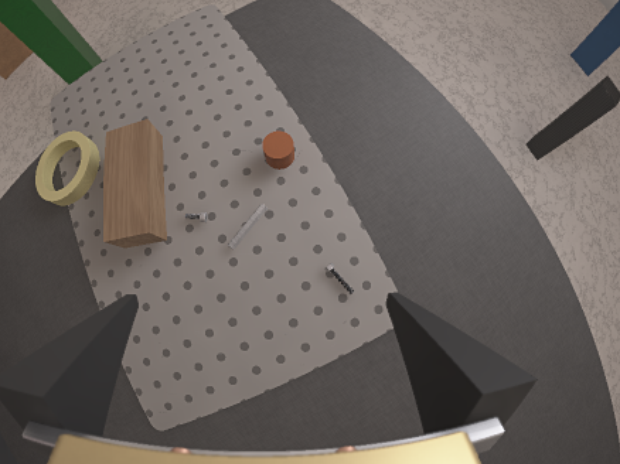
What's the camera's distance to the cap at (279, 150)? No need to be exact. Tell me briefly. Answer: It's about 0.33 meters away.
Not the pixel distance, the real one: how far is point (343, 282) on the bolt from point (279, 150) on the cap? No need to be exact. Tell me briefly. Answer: roughly 0.15 meters
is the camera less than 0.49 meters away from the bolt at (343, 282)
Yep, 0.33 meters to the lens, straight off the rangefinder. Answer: Yes
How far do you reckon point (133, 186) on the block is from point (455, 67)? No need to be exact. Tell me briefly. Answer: 1.73 meters
